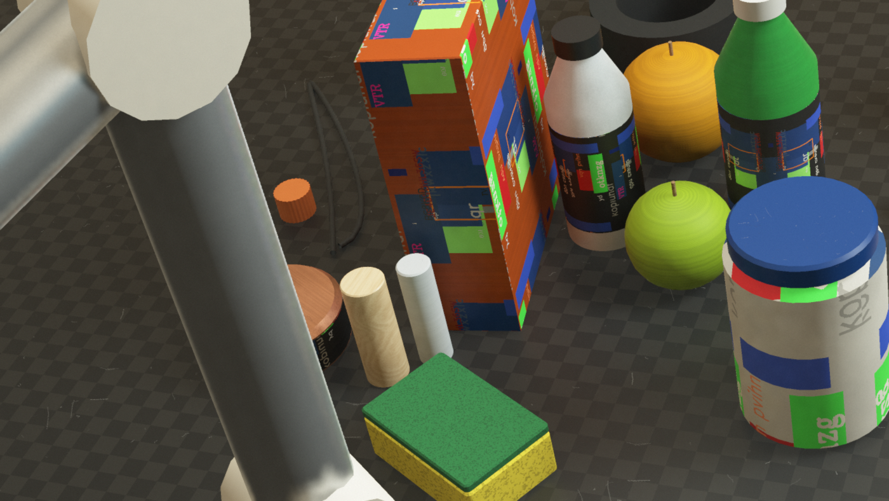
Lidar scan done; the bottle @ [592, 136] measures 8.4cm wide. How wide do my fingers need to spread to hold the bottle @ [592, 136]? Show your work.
Real size ≈ 8.4 cm, as given
There's nothing to calculate: the width is 8.4 cm.
